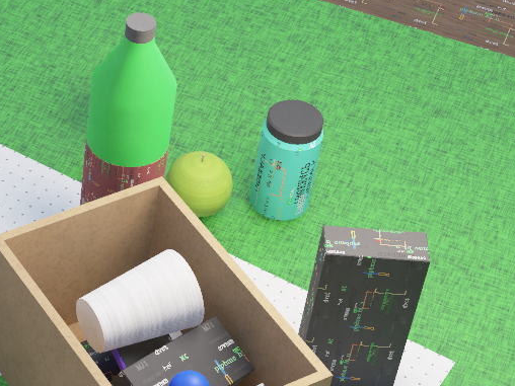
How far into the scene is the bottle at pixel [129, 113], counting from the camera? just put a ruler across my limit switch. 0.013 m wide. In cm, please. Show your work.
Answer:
Real size ≈ 8.5 cm
Endpoints: (89, 106), (172, 114)
Size in the image = sqrt((172 - 89)^2 + (114 - 106)^2) = 83 px
Focal length ≈ 1780 px
Distance from the camera = focal length * real size / size in the image = 1780 * 8.5 / 83 = 182.3 cm
